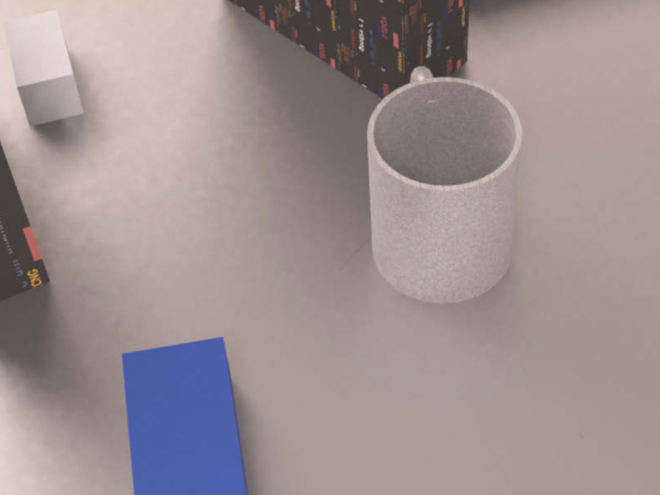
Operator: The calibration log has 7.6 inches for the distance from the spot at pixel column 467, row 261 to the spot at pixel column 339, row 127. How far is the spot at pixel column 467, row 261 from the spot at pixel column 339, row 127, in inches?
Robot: 7.6 inches
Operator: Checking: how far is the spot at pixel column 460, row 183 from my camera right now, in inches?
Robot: 38.7 inches
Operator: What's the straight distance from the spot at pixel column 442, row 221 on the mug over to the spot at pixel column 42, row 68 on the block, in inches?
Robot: 14.1 inches
